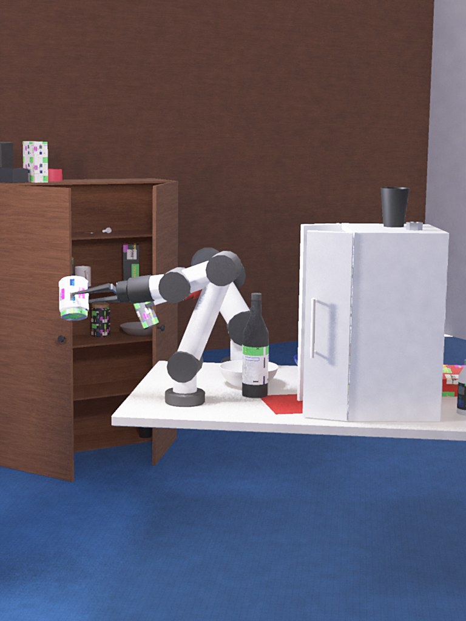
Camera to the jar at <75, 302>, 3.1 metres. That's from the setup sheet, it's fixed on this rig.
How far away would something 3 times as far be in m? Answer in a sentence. That comes to 9.3 metres.
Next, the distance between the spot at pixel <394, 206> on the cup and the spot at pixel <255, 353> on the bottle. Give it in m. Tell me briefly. 0.6 metres
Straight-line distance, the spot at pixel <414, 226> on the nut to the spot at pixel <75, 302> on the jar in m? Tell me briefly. Straight line: 1 metre.
